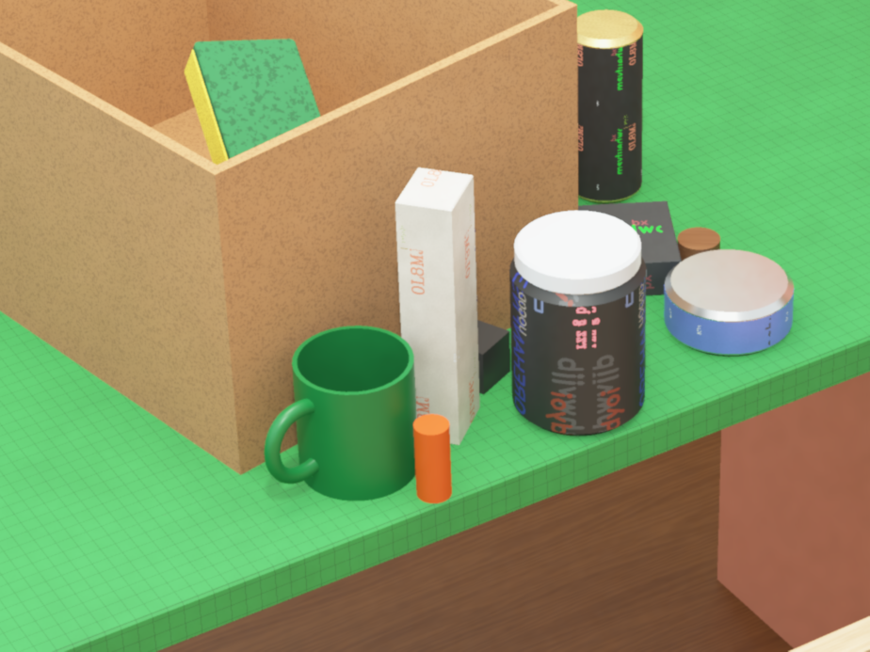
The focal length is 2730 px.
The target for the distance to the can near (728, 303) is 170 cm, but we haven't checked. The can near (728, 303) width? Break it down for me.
Depth ≈ 180.0 cm
Endpoints: (664, 302), (793, 302)
Size in pixels = 793 − 664 = 129 px
Real size = depth × size in pixels ÷ focal length = 180.0 × 129 ÷ 2730 = 8.5 cm
